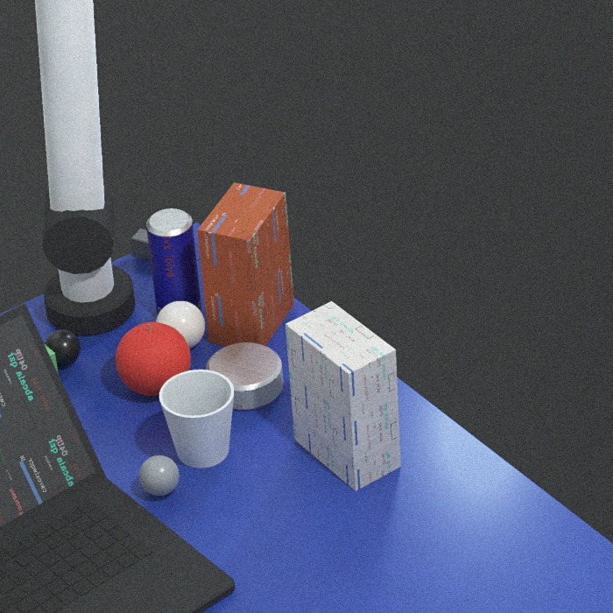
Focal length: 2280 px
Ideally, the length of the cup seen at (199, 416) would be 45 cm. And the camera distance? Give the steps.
Actual size ~ 10.5 cm
Edges: (196, 369), (196, 467)
Size in pixels = 467 - 369 = 98 px
Depth = focal length * actual size / size in pixels = 2280 * 10.5 / 98 = 244.3 cm
